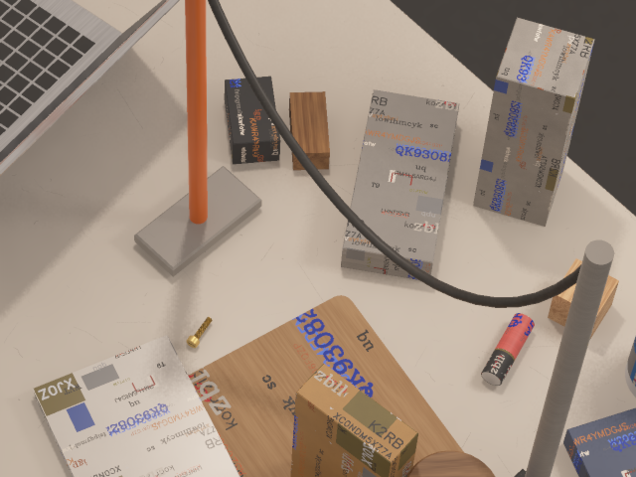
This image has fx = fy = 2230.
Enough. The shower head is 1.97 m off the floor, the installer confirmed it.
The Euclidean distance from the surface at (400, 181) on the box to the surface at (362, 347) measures 0.17 m.
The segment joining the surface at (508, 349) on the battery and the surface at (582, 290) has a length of 0.43 m.
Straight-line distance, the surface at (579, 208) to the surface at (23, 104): 0.55 m.
